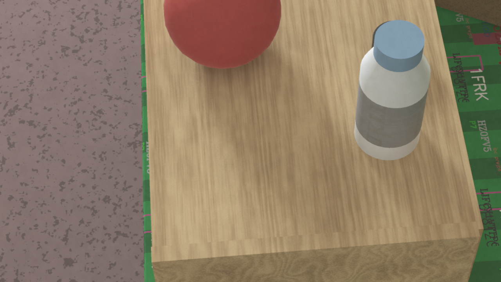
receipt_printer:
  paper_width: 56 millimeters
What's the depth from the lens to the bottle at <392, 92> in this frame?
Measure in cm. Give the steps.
Real size ≈ 4.3 cm
Edge pixels: (358, 86), (427, 94)
Size in the image = √((427 - 358)² + (94 - 86)²) = 69 px
Focal length ≈ 1170 px
Distance = focal length · real size / size in the image = 1170 · 4.3 / 69 = 72.9 cm
